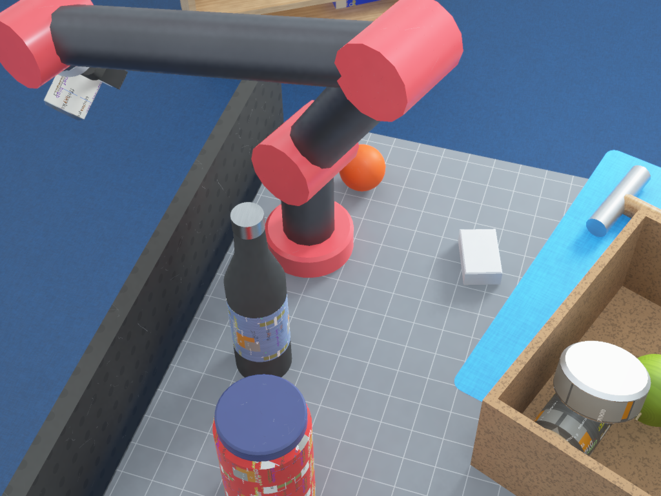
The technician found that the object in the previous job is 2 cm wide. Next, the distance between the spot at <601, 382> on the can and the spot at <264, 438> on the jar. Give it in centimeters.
31.5 cm
